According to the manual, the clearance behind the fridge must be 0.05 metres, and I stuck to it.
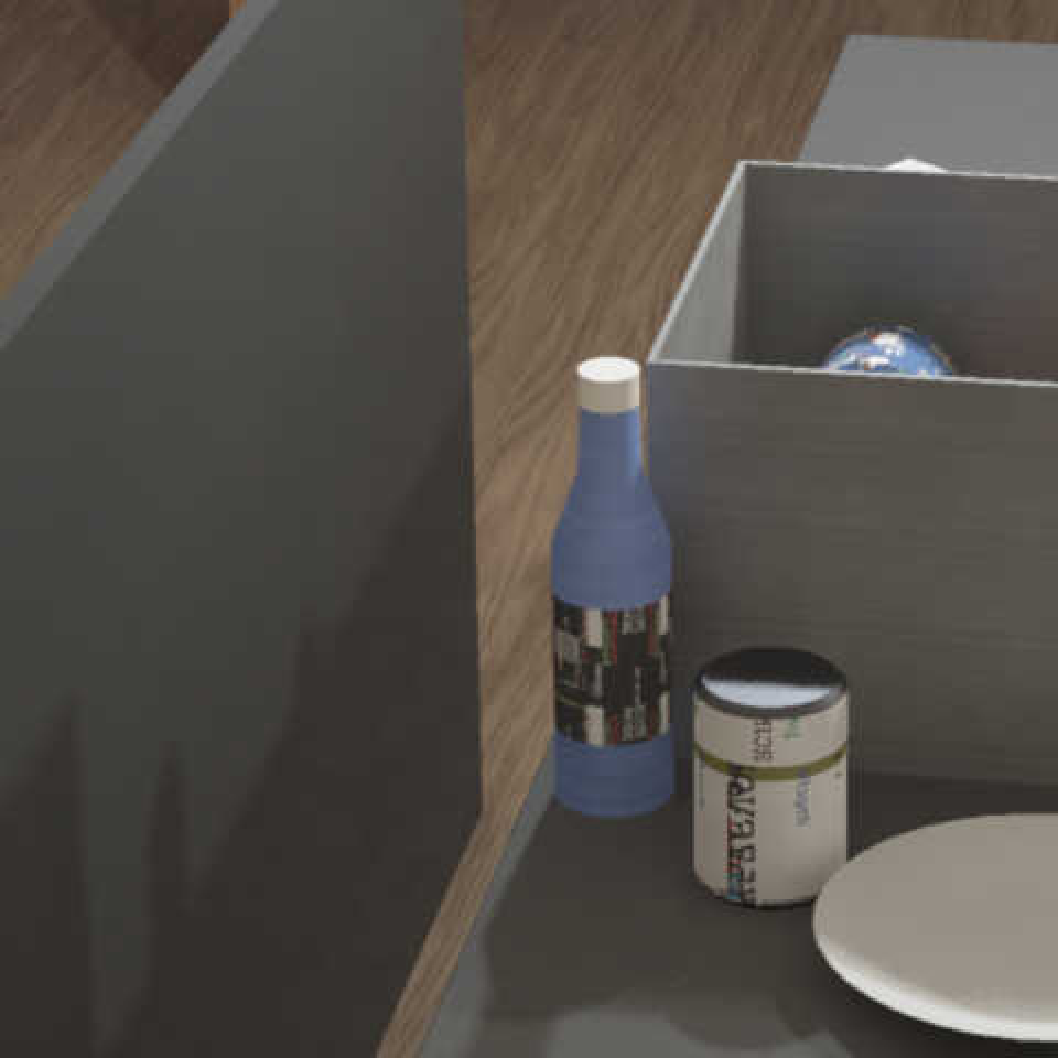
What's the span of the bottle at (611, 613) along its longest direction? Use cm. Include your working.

Depth ≈ 232.4 cm
Edge pixels: (611, 358), (611, 816)
Size in the image = 816 − 358 = 458 px
Focal length ≈ 4690 px
Actual size = depth × size in the image ÷ focal length = 232.4 × 458 ÷ 4690 = 22.7 cm
